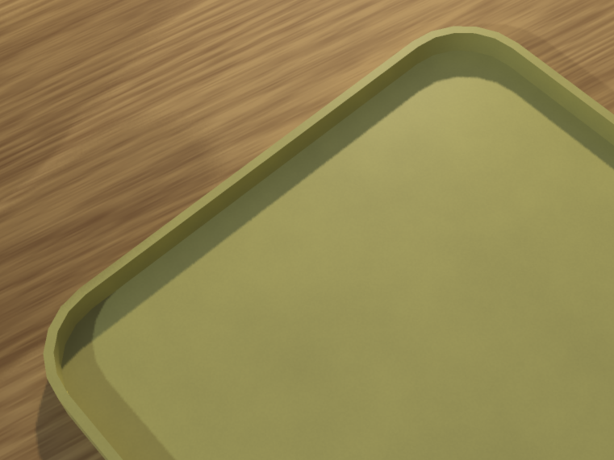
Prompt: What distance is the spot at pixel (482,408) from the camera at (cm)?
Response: 35.2 cm

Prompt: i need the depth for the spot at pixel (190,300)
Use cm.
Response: 37.7 cm

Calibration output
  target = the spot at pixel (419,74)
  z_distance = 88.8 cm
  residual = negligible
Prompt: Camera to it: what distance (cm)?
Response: 88.8 cm

